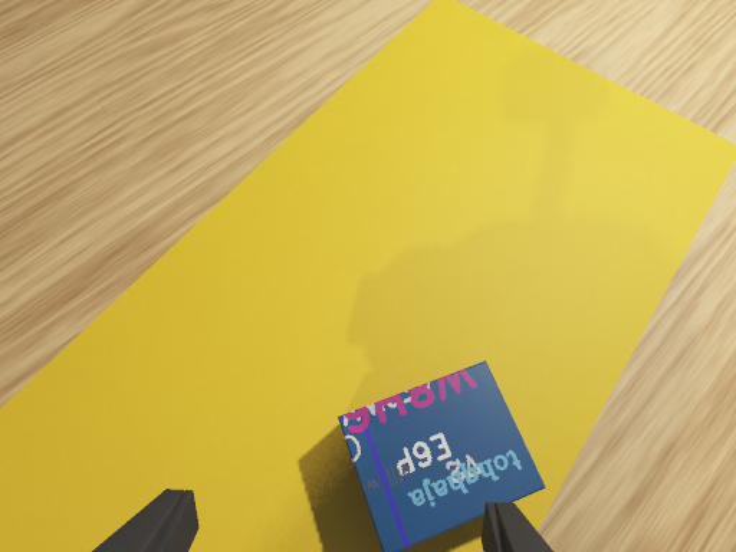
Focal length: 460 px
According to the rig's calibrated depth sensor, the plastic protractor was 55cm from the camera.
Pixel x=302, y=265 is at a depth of 24.1cm.
